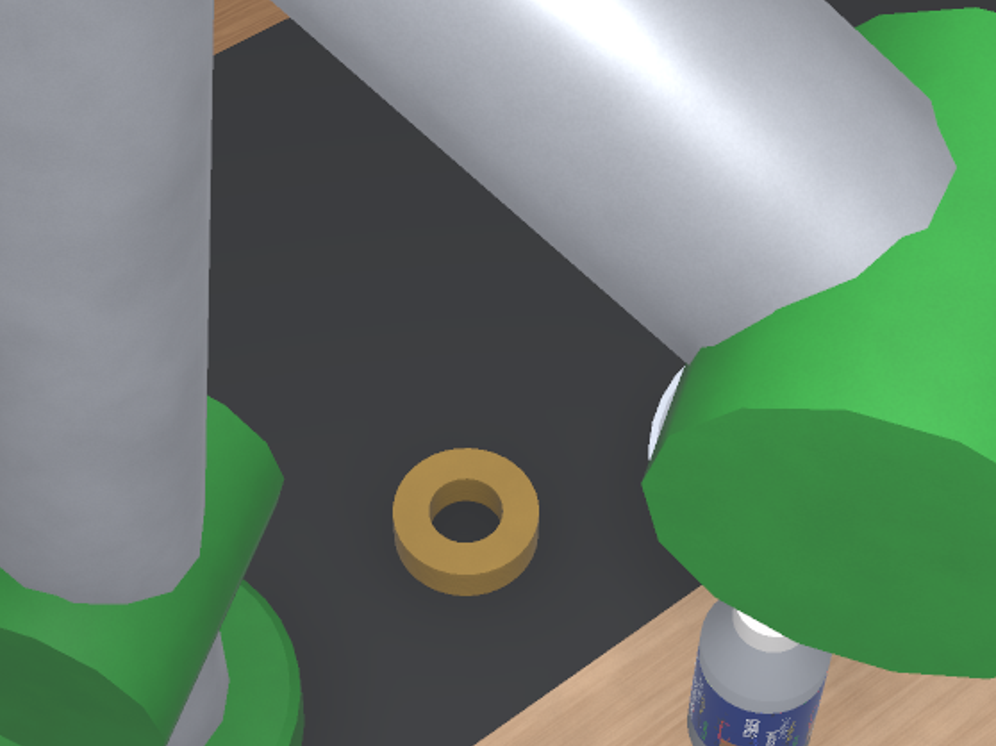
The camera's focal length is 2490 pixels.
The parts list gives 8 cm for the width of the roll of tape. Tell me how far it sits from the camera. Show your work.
Actual span ≈ 8.0 cm (your figure)
Endpoints: (393, 522), (538, 522)
Apparent span = 538 - 393 = 145 px
Depth = focal length × actual span / apparent span = 2490 × 8.0 / 145 = 137.4 cm
